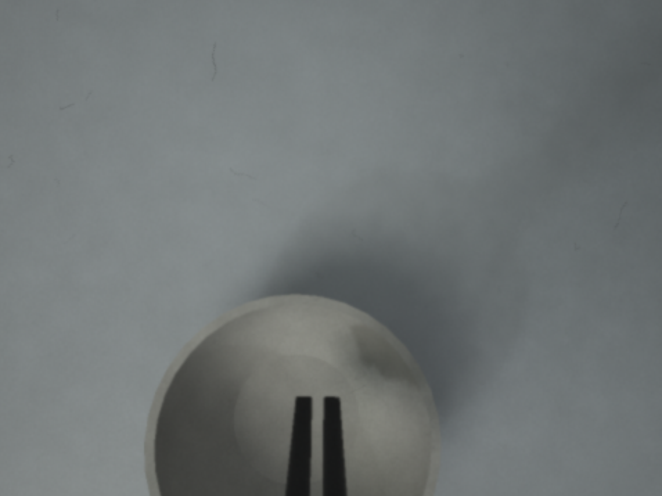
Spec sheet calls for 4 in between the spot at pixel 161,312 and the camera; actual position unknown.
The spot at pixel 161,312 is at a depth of 6.4 in.
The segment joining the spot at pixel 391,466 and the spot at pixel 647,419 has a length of 4.2 in.
